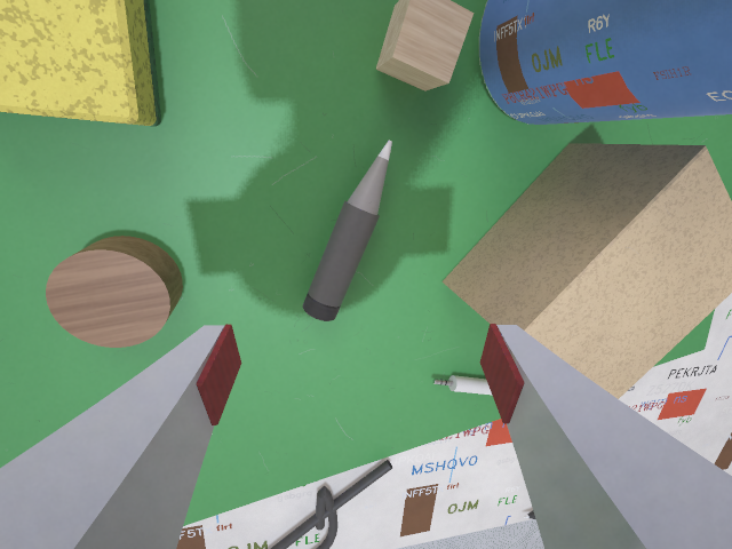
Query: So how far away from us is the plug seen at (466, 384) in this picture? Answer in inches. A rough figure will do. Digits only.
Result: 9
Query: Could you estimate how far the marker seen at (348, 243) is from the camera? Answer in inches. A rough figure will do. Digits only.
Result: 6
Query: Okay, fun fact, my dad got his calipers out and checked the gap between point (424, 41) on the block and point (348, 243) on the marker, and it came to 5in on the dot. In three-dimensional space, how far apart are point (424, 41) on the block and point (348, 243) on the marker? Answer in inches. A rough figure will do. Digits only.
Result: 5
